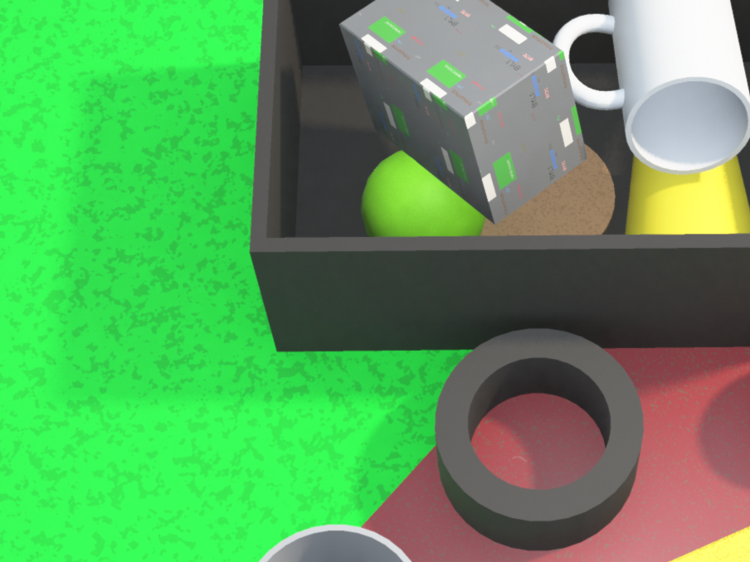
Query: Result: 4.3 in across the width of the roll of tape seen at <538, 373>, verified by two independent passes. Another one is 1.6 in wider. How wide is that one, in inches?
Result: 5.9
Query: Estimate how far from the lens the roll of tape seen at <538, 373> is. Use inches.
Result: 38.8
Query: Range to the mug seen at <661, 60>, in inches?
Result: 36.9
